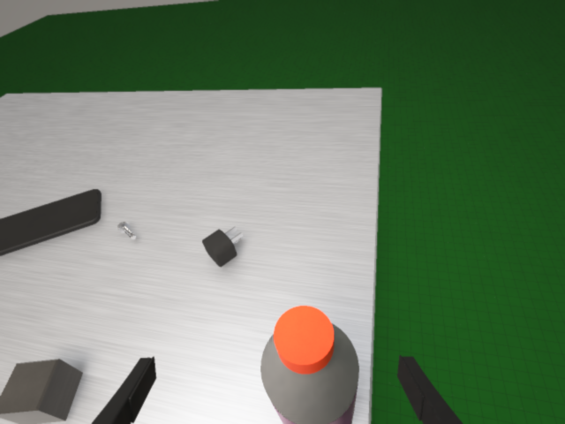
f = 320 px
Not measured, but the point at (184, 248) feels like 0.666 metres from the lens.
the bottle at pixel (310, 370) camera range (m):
0.157
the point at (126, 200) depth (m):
0.471
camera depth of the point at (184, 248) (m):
0.395
